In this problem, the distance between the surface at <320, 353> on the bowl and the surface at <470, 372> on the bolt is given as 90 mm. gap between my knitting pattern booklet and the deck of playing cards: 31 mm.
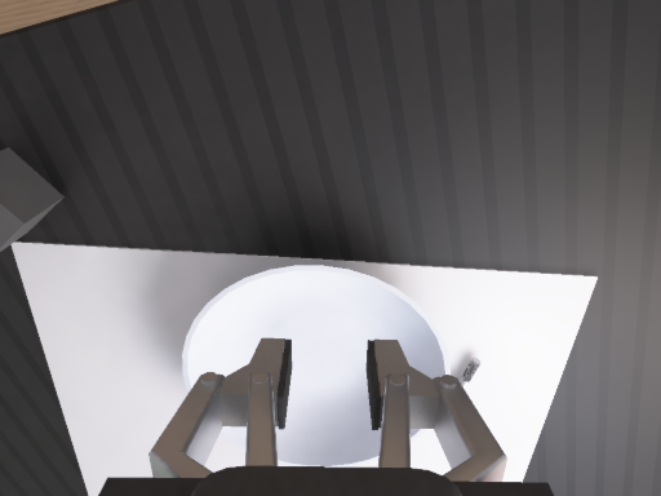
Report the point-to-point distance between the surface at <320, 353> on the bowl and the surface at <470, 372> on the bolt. 90 mm
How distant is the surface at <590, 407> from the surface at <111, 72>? About 333 mm
